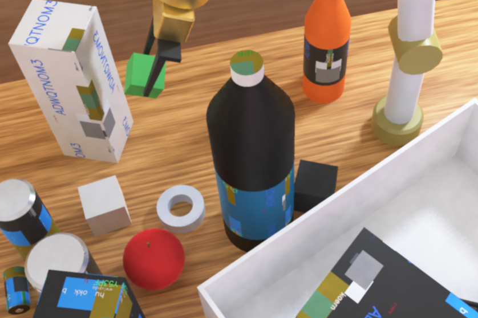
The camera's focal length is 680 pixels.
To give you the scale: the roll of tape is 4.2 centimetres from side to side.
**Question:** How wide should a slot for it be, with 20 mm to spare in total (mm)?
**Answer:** 62 mm

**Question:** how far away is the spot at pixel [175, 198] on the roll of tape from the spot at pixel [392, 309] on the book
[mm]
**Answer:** Roughly 228 mm

